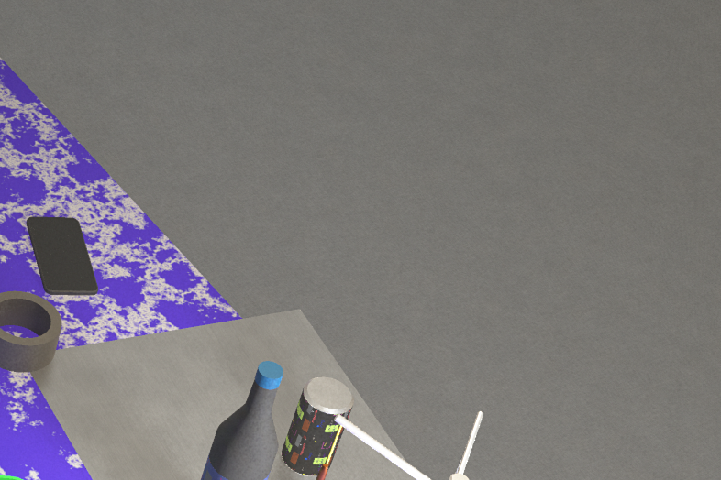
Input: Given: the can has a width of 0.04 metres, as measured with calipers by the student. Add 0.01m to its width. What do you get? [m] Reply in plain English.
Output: That comes to 0.05m.
